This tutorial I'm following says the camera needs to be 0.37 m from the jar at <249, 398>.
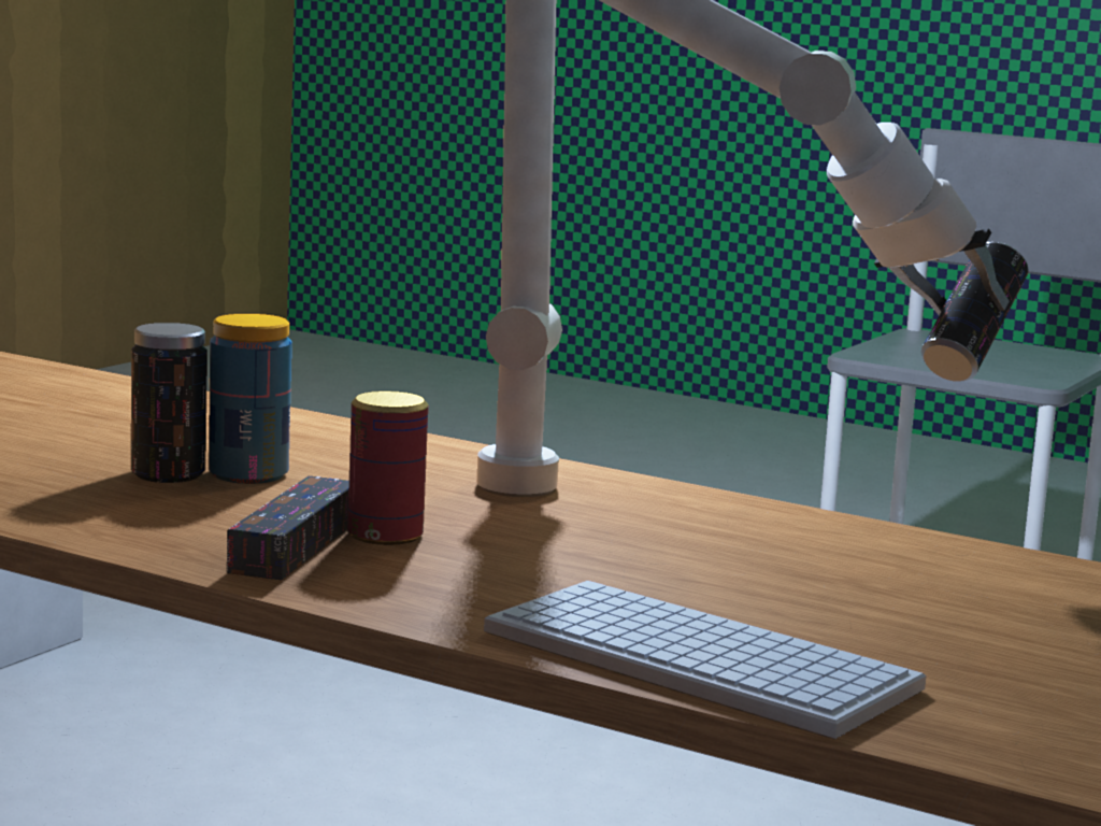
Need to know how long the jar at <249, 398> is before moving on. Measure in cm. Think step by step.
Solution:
Distance from the camera ≈ 187.6 cm
Endpoints: (248, 483), (251, 314)
Size in the image = √((251 - 248)² + (483 - 314)²) = 169 px
Focal length ≈ 2000 px
Actual size = distance from the camera × size in the image / focal length = 187.6 × 169 / 2000 = 15.9 cm
